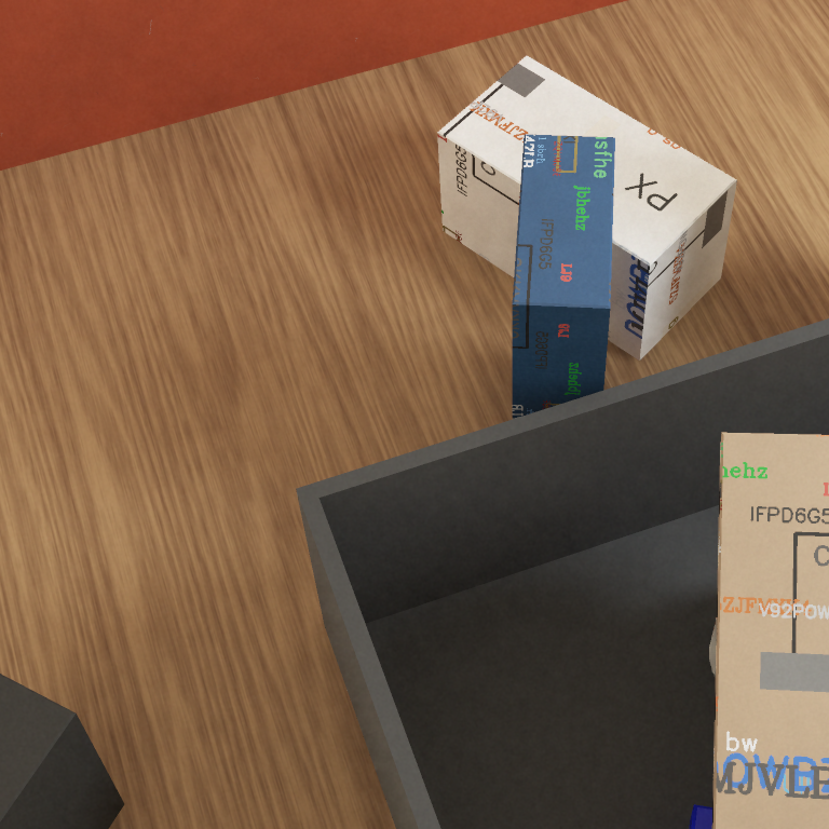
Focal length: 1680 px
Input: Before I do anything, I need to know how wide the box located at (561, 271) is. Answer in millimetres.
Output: 37
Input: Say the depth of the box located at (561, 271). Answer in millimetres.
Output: 654
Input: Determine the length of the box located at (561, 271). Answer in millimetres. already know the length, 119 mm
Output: 119
